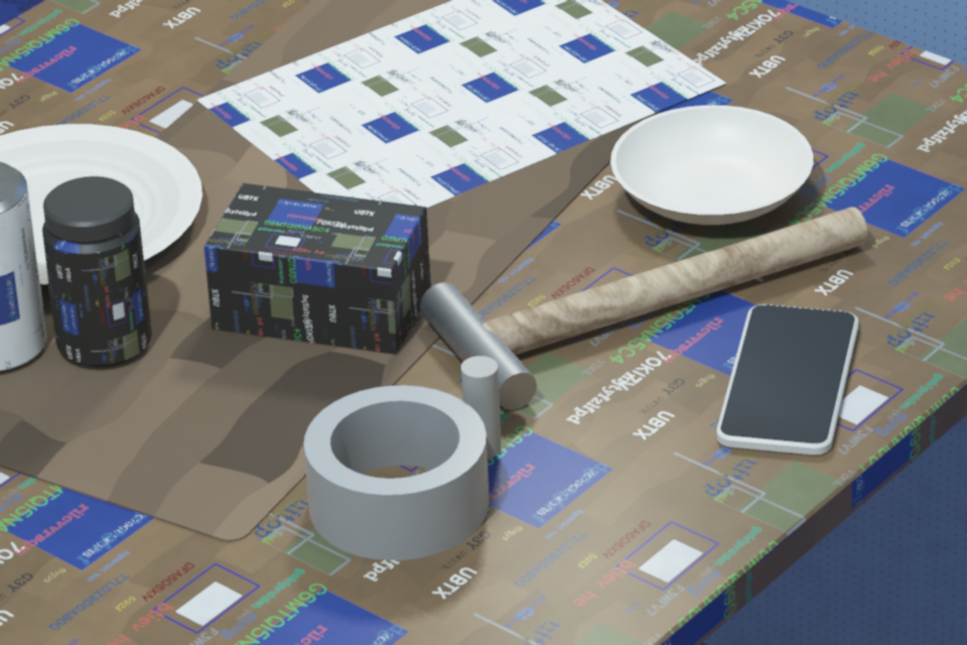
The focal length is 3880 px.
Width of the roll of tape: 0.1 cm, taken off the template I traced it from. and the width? About 0.1 m, going by the photo. Is 0.1 cm a typo?
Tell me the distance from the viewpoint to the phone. 2.37 m
